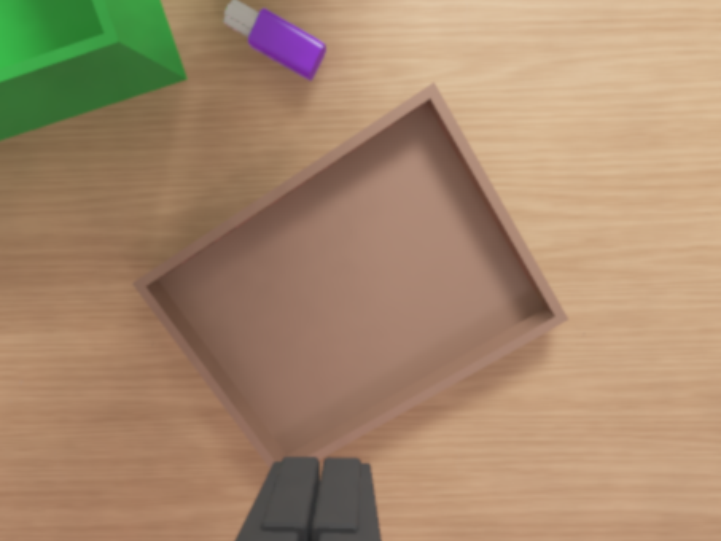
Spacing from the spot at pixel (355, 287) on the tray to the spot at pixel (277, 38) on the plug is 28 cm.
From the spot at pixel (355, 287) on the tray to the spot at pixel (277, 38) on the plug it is 28 cm.
